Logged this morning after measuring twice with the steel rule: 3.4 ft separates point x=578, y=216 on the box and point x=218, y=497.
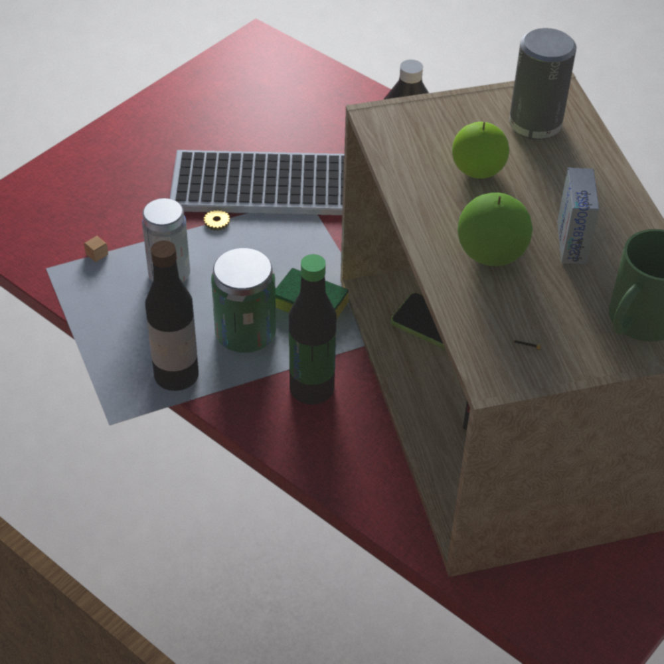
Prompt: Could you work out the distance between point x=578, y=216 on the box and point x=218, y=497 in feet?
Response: 3.4 ft

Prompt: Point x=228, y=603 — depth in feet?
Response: 6.1 ft

